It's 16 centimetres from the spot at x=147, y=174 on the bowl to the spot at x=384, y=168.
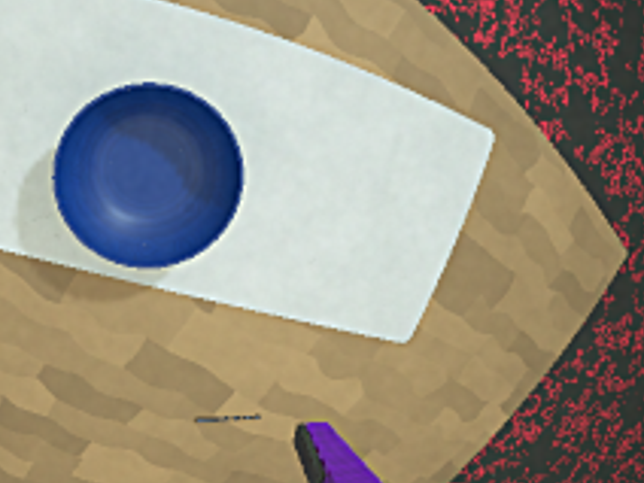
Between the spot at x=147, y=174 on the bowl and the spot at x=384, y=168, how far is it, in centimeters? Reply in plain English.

Measured point to point, the spot at x=147, y=174 on the bowl and the spot at x=384, y=168 are 16cm apart.

